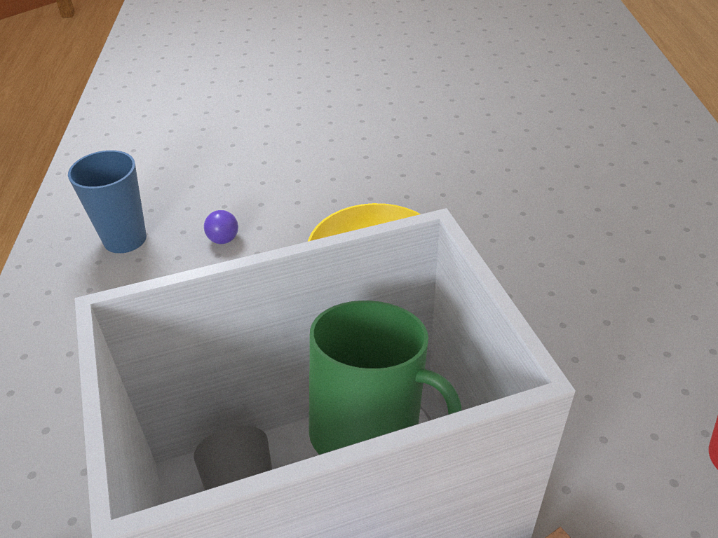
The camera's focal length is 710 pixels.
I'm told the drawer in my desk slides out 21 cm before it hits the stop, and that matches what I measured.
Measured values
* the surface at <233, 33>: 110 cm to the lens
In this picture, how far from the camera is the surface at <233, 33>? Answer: 110 cm.
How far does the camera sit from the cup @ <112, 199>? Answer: Approximately 68 cm.
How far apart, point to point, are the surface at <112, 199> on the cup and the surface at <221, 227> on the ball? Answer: Approximately 10.6 cm.
